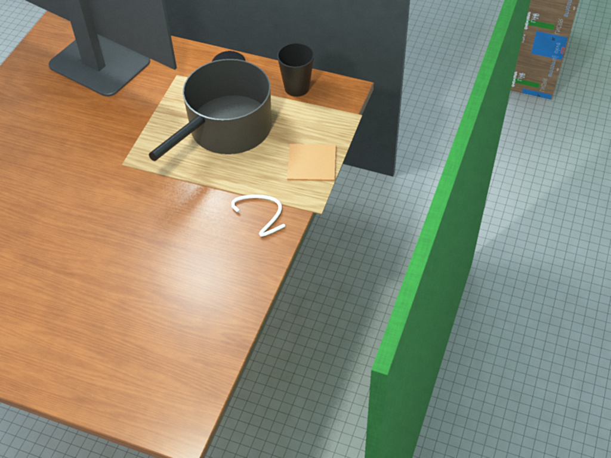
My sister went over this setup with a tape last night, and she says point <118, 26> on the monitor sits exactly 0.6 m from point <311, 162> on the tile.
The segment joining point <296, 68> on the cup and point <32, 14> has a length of 1.8 m.
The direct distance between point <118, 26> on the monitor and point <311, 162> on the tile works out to 0.6 m.
